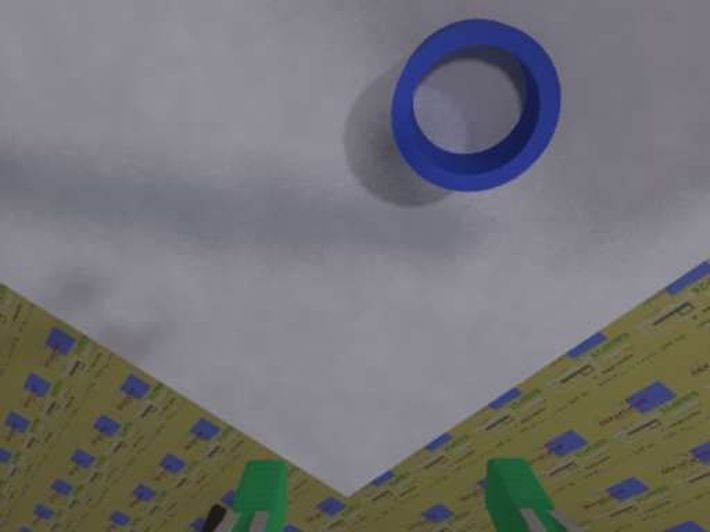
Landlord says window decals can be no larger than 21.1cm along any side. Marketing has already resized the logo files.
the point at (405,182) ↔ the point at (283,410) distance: 29.5cm
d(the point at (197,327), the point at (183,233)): 10.6cm
